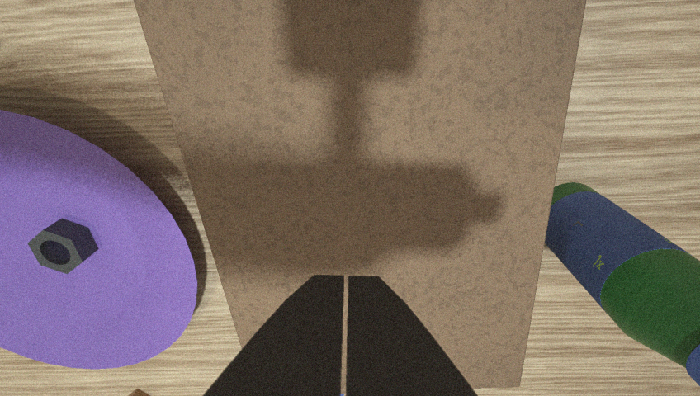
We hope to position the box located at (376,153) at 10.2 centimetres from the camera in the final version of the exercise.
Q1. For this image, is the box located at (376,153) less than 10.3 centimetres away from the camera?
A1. No

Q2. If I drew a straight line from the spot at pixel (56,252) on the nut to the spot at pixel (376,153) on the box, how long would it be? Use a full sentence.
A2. The spot at pixel (56,252) on the nut and the spot at pixel (376,153) on the box are 25.9 centimetres apart.

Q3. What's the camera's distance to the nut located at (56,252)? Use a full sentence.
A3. Along the camera's viewing axis, the nut located at (56,252) is 25.4 centimetres out.

